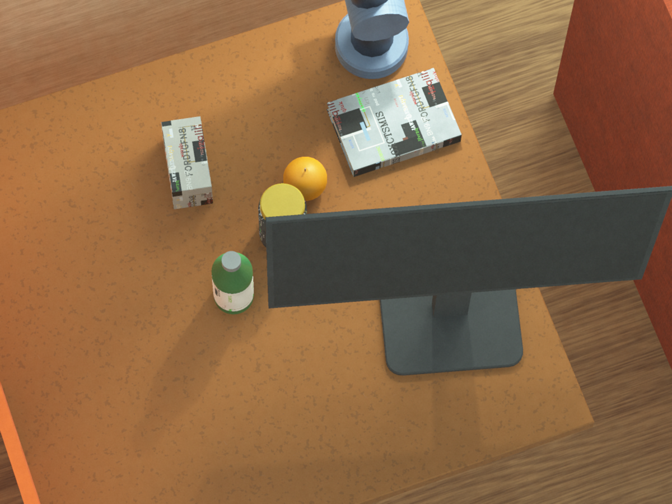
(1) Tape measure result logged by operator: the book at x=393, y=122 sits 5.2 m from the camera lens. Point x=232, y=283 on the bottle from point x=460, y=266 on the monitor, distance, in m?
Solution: 0.47 m
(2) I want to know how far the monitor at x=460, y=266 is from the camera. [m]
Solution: That's 4.77 m.
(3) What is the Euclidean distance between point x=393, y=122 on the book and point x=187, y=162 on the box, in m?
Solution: Straight line: 0.44 m.
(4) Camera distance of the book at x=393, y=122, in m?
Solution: Based on your figure, 5.2 m.
